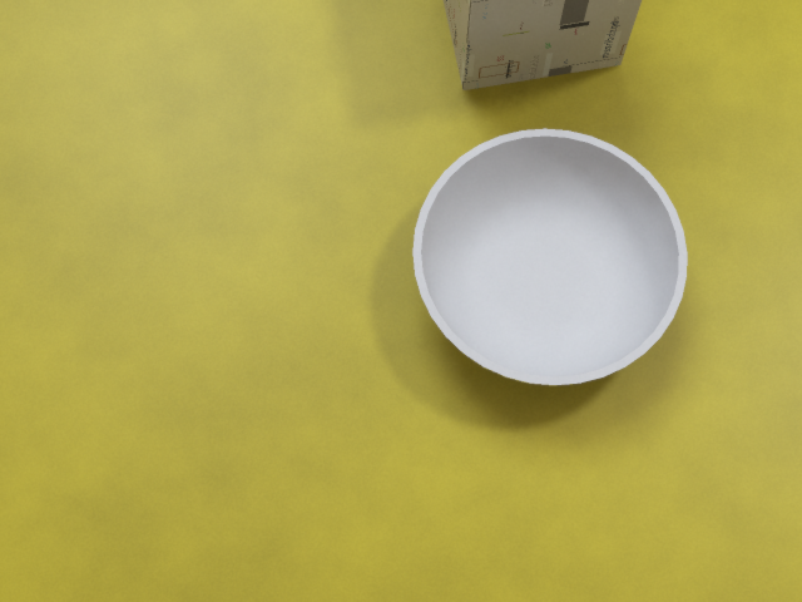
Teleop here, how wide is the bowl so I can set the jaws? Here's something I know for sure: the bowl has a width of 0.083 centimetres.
That 0.083 centimetres doesn't fit this picture. I'd estimate 9.8 centimetres.
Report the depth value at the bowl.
About 47.1 centimetres.
